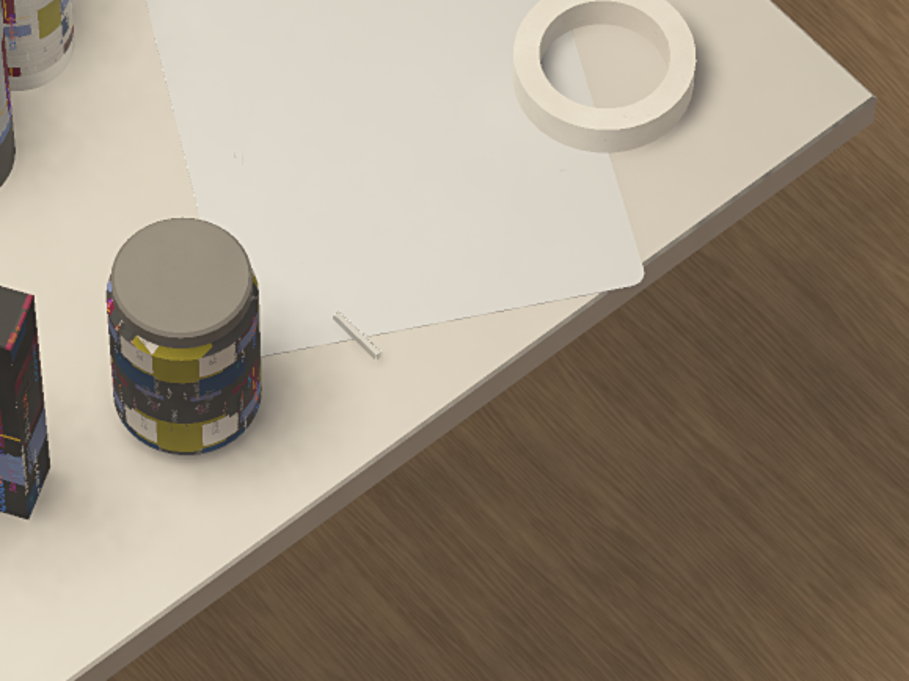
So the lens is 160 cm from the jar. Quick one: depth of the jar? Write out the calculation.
Depth ≈ 160.0 cm (your figure)
There's nothing to calculate: the depth is 160.0 cm.
